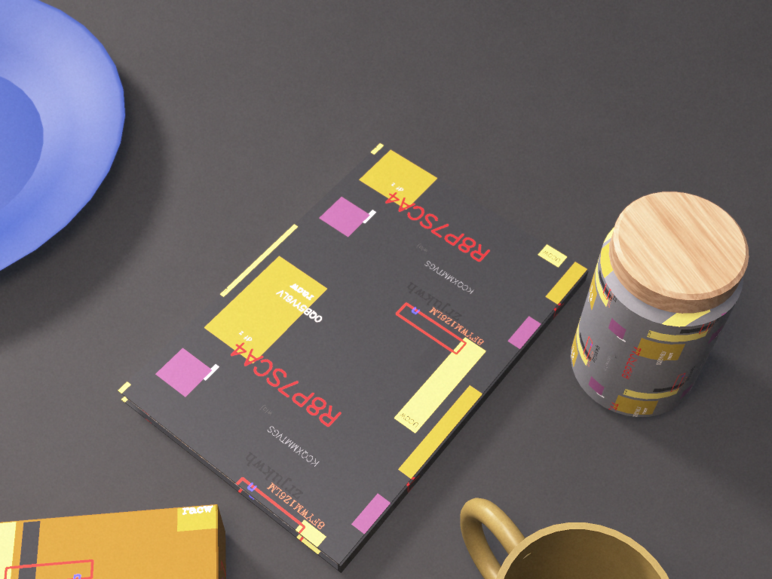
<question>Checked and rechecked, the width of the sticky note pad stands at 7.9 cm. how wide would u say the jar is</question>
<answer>6.6 cm</answer>
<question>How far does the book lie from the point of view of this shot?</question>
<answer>58.8 cm</answer>
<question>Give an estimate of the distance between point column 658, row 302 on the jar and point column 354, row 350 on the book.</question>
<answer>17.2 cm</answer>
